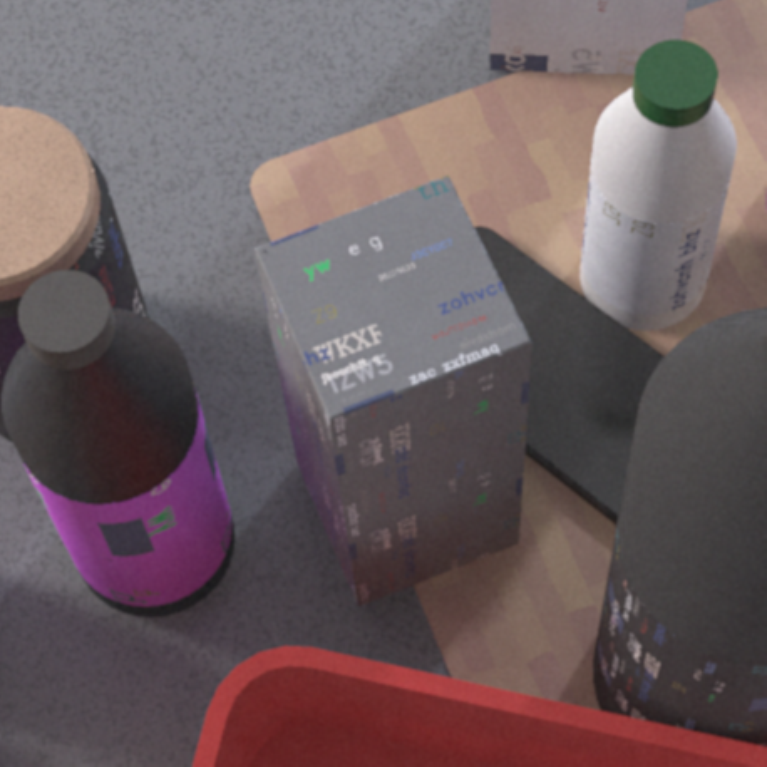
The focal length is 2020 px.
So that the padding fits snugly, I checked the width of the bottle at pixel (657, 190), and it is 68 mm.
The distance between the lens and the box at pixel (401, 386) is 851 mm.
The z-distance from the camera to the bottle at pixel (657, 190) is 989 mm.
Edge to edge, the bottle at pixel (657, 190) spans 68 mm.
